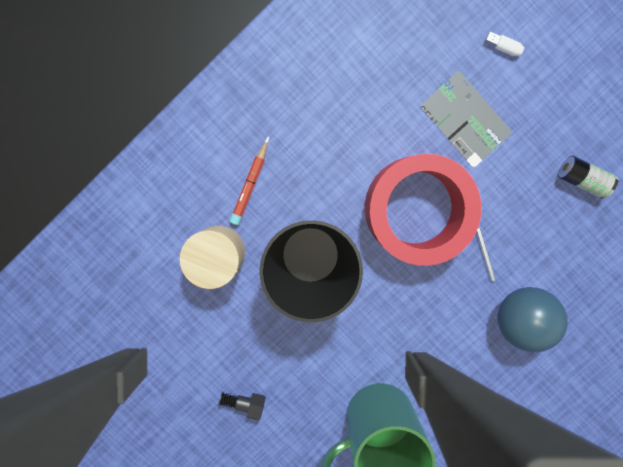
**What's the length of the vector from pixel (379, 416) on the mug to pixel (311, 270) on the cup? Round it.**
16 centimeters

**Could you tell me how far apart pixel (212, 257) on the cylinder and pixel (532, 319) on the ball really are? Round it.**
31 centimeters

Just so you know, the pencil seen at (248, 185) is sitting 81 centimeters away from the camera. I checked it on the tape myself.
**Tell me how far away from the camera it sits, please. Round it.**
81 centimeters

